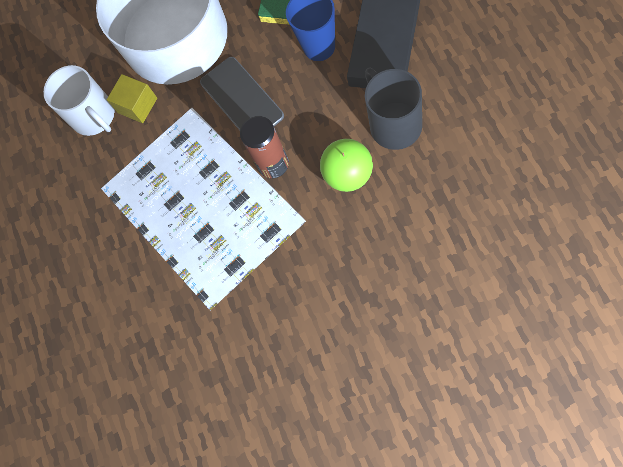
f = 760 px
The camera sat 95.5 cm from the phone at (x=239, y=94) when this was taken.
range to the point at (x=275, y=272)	88.6 cm
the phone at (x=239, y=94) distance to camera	95.5 cm
